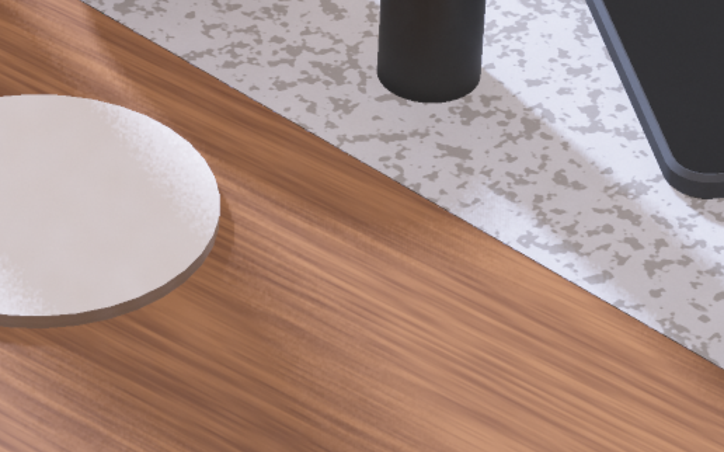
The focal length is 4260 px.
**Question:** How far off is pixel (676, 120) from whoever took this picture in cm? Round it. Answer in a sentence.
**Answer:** Relative to the camera, pixel (676, 120) sits at a depth of 113 cm.

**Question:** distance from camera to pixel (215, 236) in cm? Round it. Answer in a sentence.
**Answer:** Seen from the camera, pixel (215, 236) lies at a depth of 110 cm.

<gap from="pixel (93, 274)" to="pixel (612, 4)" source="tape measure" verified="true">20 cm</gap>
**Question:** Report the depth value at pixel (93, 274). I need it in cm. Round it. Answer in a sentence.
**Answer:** Pixel (93, 274) is at a depth of 118 cm.

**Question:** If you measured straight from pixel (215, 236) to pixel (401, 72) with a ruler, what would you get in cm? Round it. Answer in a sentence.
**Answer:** The Euclidean distance from pixel (215, 236) to pixel (401, 72) measures 9 cm.

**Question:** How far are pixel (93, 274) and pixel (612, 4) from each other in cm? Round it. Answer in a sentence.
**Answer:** The segment joining pixel (93, 274) and pixel (612, 4) has a length of 20 cm.

